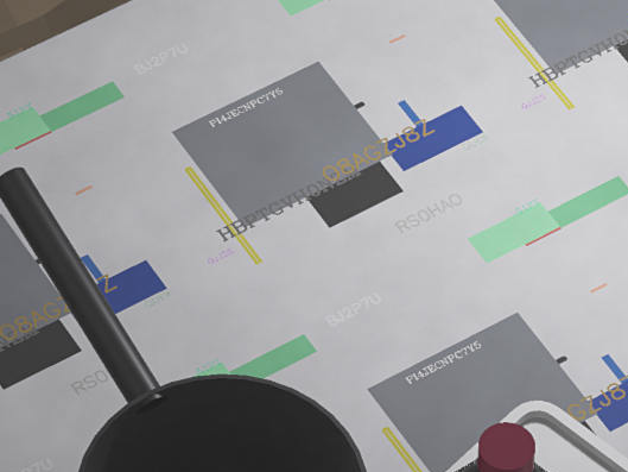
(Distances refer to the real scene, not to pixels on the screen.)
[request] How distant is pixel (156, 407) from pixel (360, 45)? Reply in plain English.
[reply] They're about 0.37 meters apart.
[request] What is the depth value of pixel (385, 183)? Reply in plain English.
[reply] Estimated at 2.83 meters.
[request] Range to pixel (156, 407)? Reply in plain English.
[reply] Approximately 2.63 meters.
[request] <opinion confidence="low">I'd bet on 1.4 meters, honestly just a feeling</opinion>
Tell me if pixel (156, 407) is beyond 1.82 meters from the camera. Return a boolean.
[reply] True
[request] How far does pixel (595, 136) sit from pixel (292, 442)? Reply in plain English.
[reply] Around 0.33 meters.
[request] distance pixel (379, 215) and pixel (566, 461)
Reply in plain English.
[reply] They're about 0.22 meters apart.
